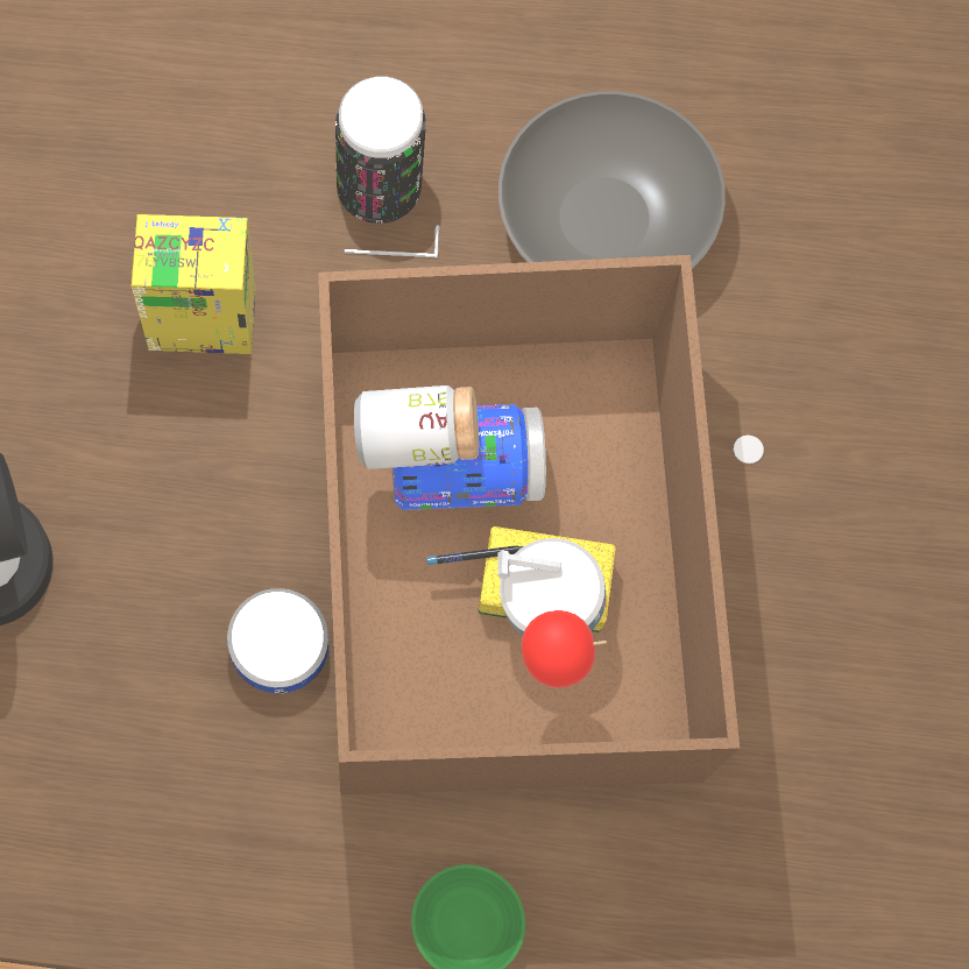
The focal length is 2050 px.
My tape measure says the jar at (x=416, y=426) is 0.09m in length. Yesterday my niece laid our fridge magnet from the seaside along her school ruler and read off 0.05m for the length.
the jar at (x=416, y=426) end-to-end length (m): 0.09
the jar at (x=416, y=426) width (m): 0.06
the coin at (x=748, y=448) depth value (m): 1.62
